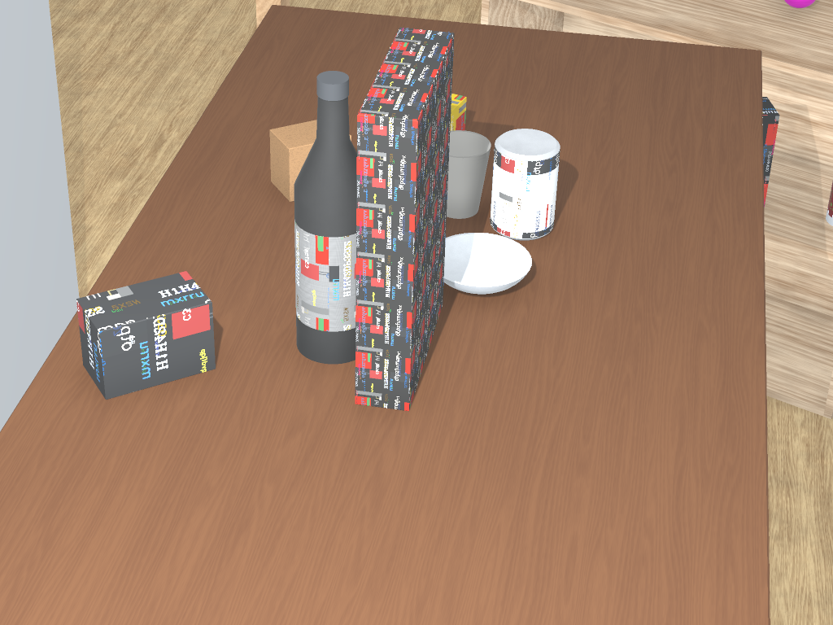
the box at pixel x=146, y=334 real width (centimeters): 13
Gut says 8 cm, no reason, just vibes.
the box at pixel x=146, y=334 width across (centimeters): 13
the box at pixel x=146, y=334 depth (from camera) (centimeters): 158
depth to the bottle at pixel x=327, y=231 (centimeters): 157
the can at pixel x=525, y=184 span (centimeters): 13
